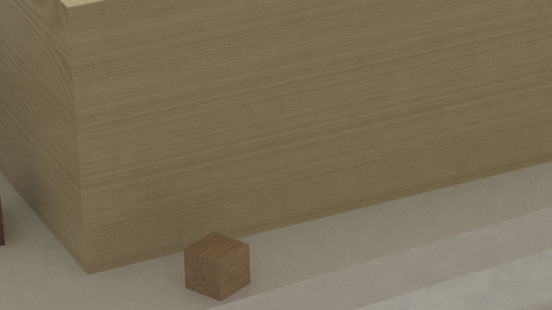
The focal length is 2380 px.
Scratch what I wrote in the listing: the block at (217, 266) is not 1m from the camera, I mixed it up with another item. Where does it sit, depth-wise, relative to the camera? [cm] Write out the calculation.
Actual size ≈ 3.7 cm
Opposite edges: (185, 267), (249, 265)
Apparent size = sqrt((249 - 185)^2 + (267 - 265)^2) = 64 px
Distance from the camera = focal length * actual size / apparent size = 2380 * 3.7 / 64 = 137.6 cm
